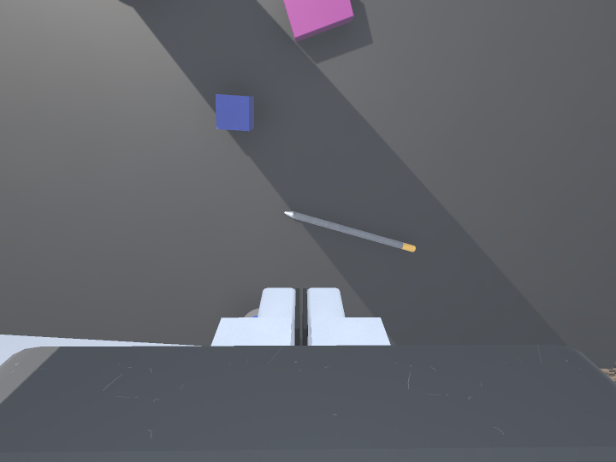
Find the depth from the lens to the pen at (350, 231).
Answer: 14.1 inches.
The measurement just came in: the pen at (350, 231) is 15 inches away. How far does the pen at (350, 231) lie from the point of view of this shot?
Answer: 15 inches.
